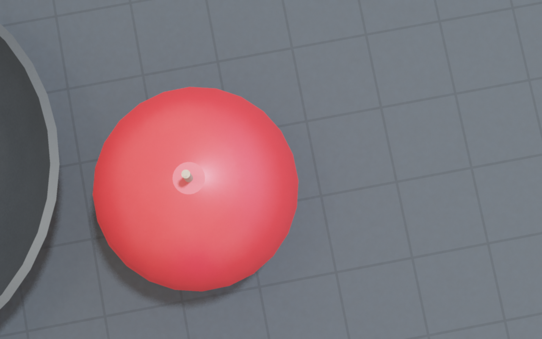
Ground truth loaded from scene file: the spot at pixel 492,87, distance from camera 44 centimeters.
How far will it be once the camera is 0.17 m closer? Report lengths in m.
0.27 m.
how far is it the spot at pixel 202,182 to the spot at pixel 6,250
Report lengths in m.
0.114 m.
